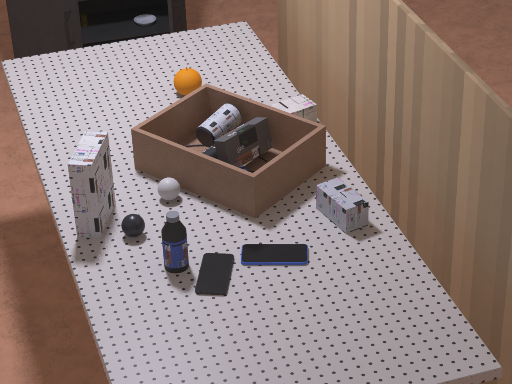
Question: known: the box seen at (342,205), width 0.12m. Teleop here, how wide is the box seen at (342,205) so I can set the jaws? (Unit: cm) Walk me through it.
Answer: Real size ≈ 12.0 cm, as given
There's nothing to calculate: the width is 12.0 cm.
